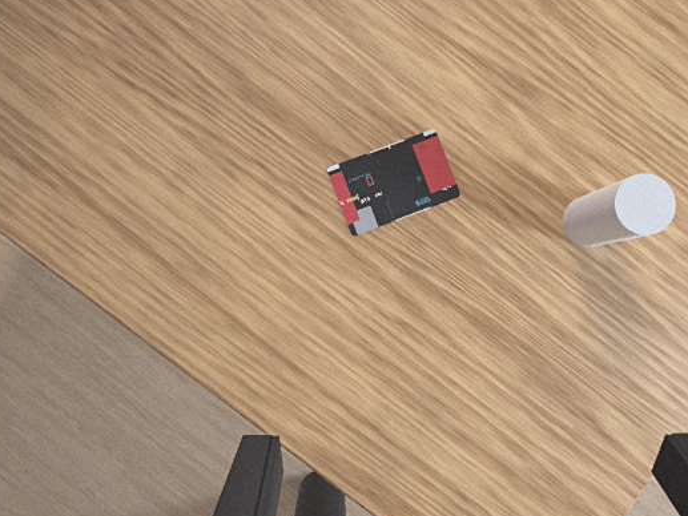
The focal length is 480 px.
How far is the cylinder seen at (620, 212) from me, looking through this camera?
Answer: 291 mm
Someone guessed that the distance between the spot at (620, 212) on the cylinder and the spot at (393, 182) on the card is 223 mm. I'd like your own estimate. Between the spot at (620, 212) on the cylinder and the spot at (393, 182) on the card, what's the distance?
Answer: 149 mm
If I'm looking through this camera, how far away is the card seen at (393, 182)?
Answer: 356 mm
